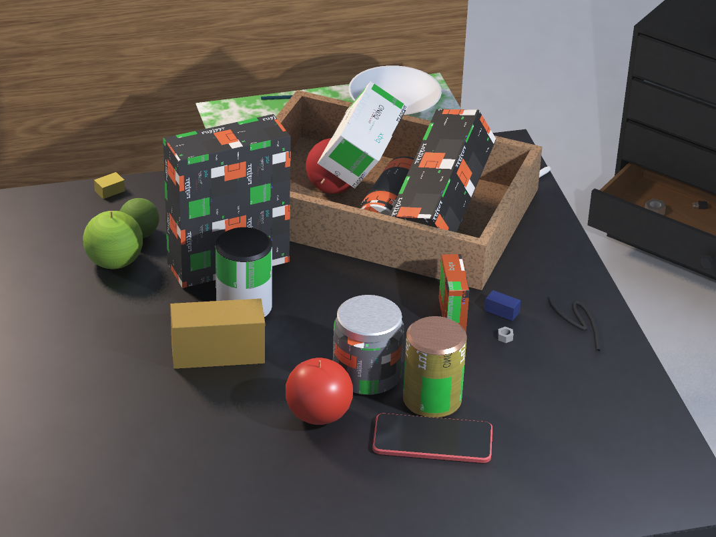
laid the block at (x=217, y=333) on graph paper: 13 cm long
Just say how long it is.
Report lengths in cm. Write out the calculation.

Real size: about 13.0 cm (from the question)
There's nothing to calculate: the length is 13.0 cm.
